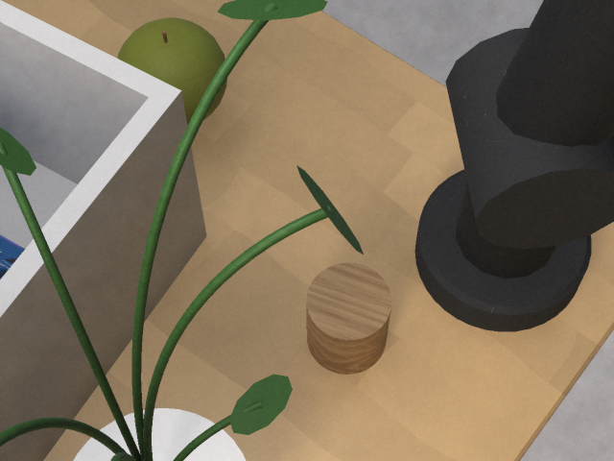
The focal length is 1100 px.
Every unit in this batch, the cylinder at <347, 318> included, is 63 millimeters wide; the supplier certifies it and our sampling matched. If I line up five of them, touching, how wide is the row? That comes to 315 millimeters.
